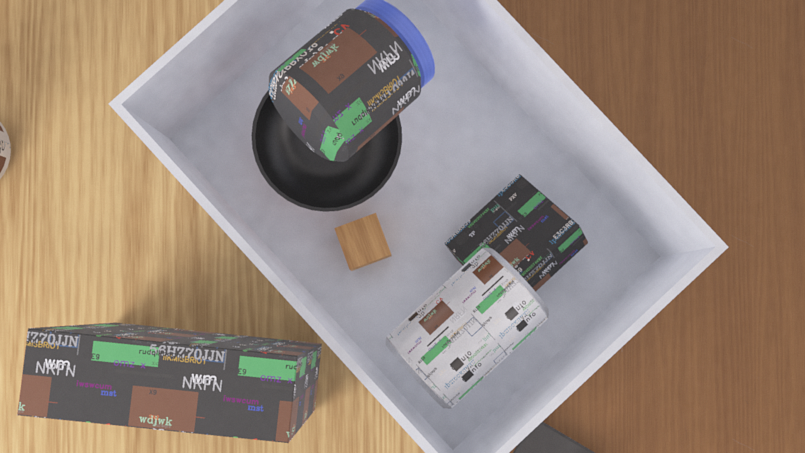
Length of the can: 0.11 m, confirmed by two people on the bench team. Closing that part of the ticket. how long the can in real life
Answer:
The longest visible dimension of the can is 0.11 m.
